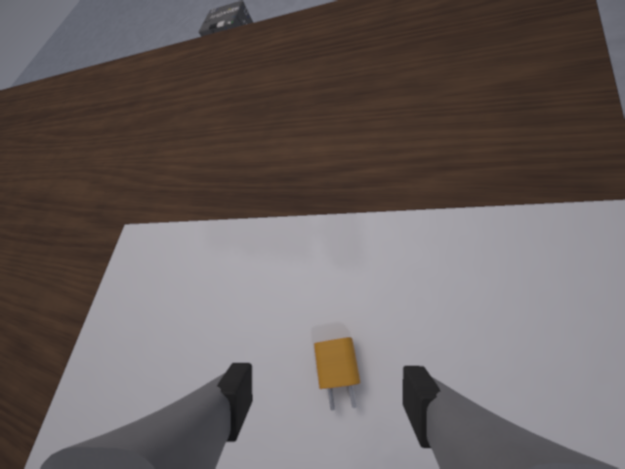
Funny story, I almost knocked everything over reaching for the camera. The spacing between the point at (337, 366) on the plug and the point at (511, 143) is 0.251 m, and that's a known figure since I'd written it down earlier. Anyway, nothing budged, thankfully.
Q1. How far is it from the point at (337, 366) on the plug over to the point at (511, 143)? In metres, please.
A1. 0.251 m

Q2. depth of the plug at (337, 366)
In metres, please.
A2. about 0.202 m

